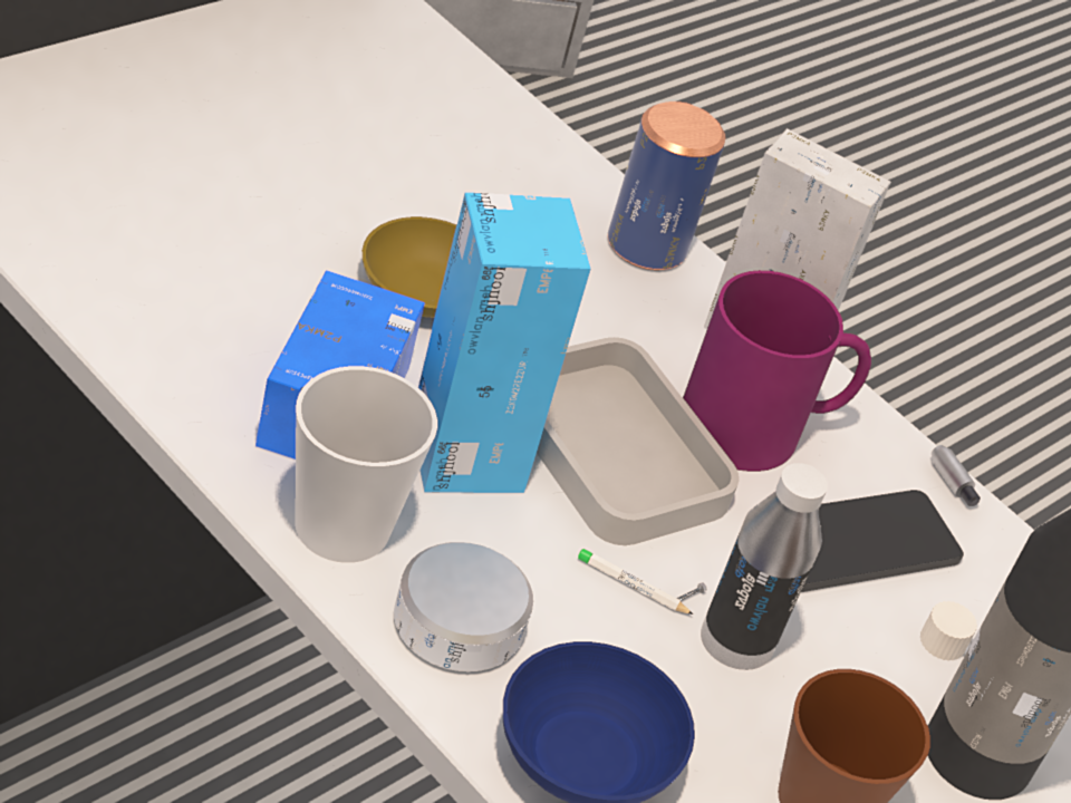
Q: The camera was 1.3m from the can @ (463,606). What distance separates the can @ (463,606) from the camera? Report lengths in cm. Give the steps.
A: Distance: about 130.0 cm (as stated)
So the depth is 130.0 cm.
